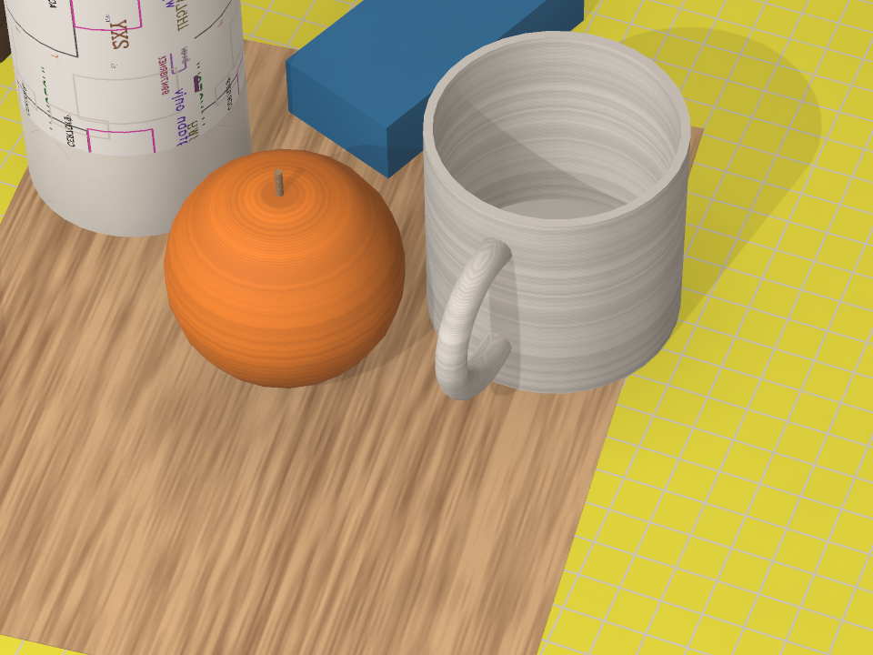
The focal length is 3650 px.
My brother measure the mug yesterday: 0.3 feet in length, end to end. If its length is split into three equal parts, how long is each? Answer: It works out to 0.1 feet.
